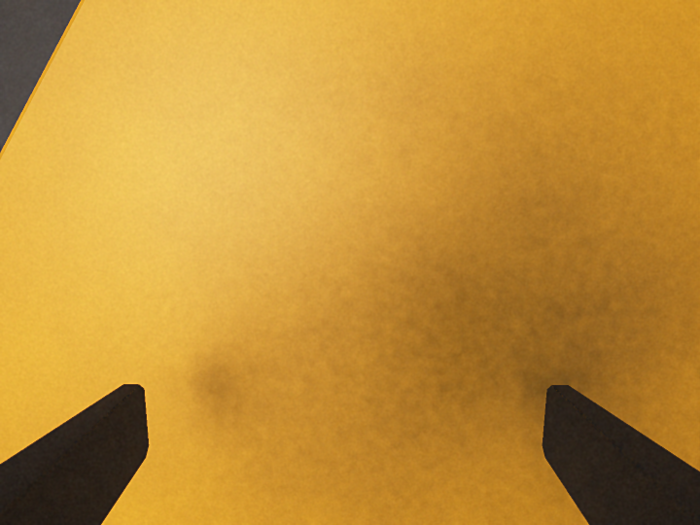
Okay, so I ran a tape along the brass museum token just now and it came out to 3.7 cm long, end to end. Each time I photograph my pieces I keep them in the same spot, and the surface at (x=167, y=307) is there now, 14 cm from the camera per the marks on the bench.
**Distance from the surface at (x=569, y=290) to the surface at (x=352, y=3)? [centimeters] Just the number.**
9.9

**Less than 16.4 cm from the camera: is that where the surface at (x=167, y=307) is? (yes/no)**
yes

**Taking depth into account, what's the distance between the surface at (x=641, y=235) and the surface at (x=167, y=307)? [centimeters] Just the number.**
13.7

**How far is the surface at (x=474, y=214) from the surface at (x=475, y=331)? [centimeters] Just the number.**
3.4

